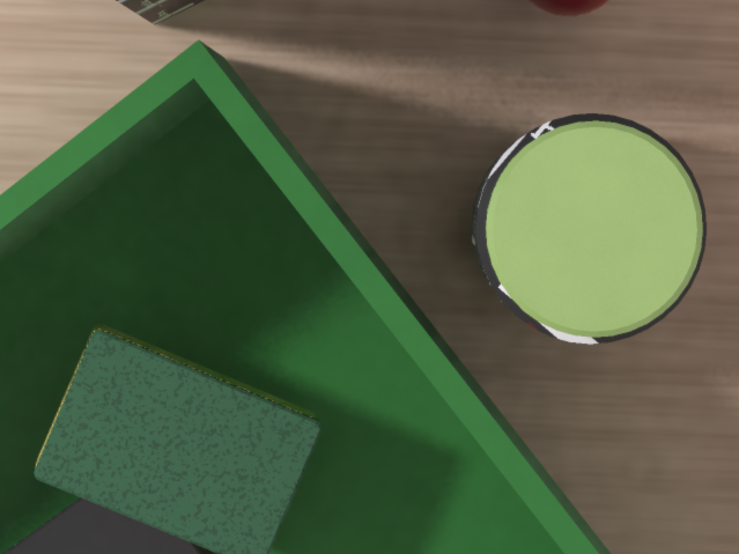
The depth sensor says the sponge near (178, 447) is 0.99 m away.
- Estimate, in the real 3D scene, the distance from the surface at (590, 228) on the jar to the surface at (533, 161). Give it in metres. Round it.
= 0.03
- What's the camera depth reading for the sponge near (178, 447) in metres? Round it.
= 0.99
